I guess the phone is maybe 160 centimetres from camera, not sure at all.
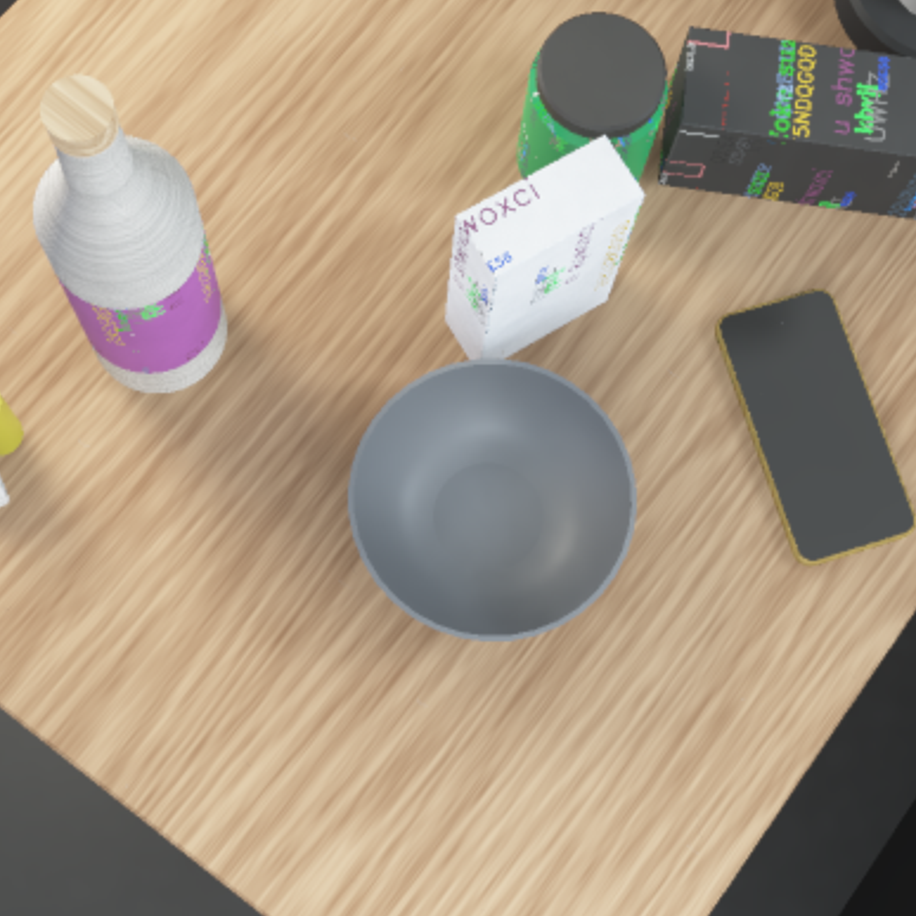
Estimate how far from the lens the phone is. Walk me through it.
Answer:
Physical size ≈ 7.4 cm
Opposite edges: (756, 446), (874, 404)
Apparent size = sqrt((874 - 756)^2 + (446 - 404)^2) = 125 px
Focal length ≈ 1870 px
Depth = focal length * physical size / apparent size = 1870 * 7.4 / 125 = 110.7 cm
